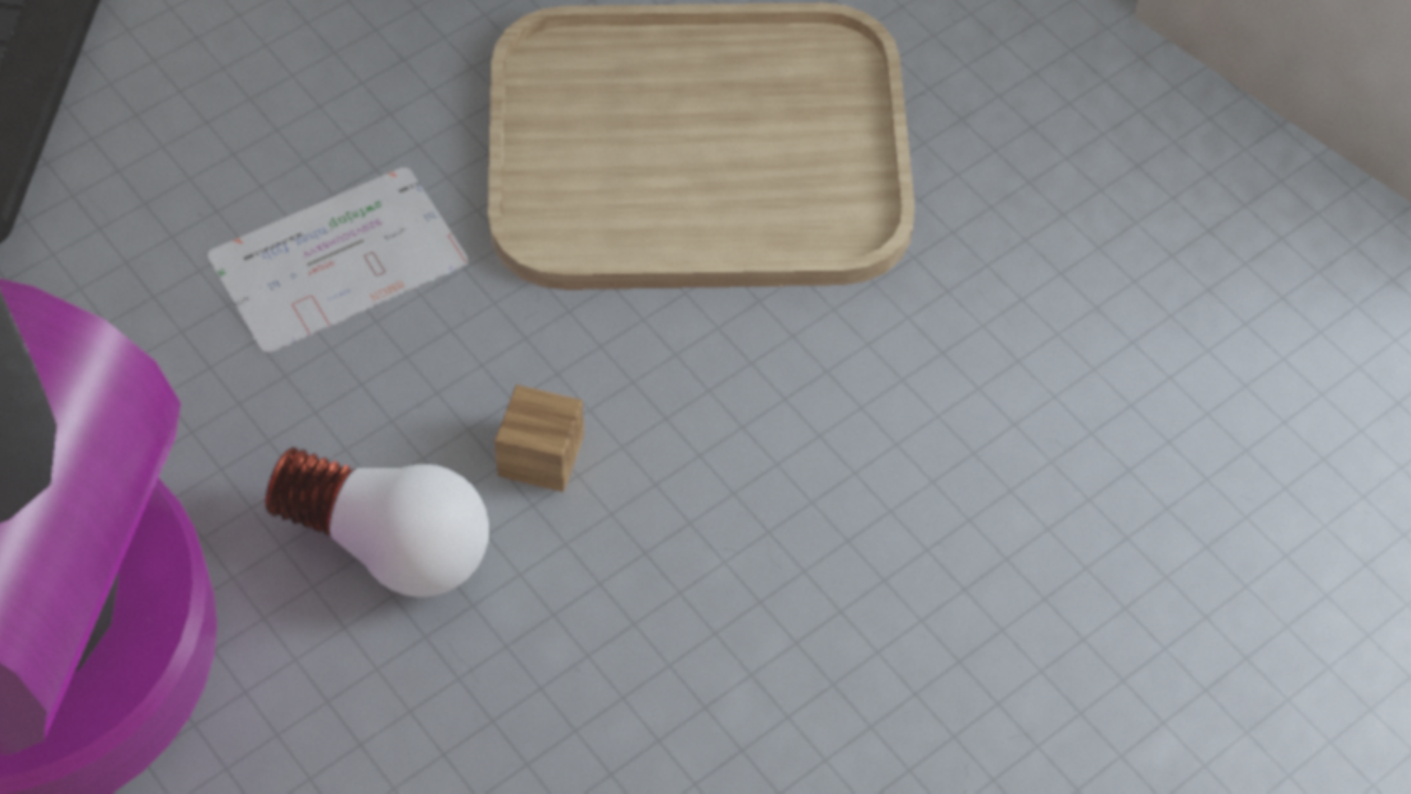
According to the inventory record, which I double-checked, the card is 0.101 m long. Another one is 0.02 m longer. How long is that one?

0.121 m.

